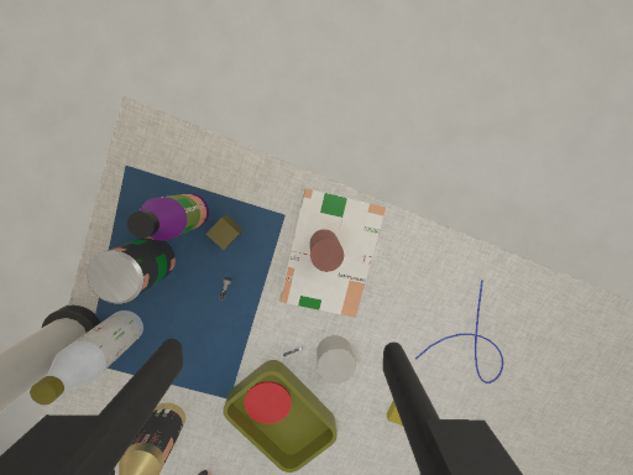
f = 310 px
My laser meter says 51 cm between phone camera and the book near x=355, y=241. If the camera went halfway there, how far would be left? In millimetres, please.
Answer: That would be 255 mm.
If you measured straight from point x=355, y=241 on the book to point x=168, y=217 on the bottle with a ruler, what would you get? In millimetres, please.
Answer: It comes to 281 mm.
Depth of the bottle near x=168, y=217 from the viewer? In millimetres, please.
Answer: The camera is 377 mm from the bottle near x=168, y=217.
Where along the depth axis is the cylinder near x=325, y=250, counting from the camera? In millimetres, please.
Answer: 425 mm from the camera.
